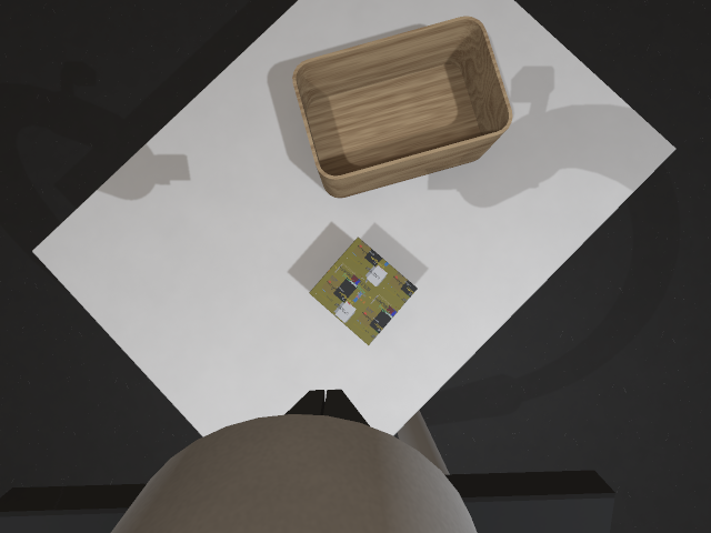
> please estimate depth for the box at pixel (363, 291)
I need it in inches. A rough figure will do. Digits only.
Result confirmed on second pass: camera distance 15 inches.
15
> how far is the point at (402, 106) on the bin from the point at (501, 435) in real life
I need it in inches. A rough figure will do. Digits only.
43
